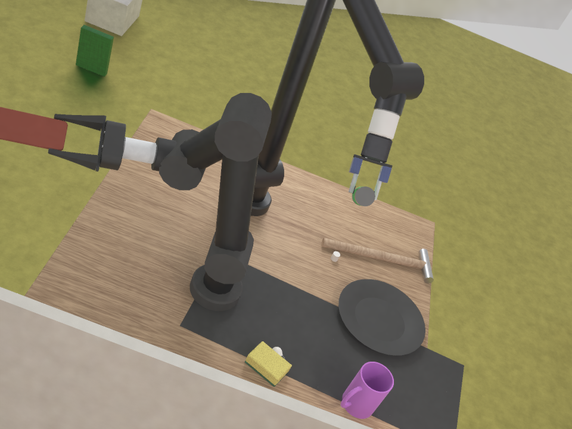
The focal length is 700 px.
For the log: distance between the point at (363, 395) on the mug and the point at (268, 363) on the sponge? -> Around 0.22 m
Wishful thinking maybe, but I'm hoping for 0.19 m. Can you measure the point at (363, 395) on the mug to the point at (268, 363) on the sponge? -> Around 0.22 m
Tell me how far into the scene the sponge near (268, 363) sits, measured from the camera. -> Around 1.58 m
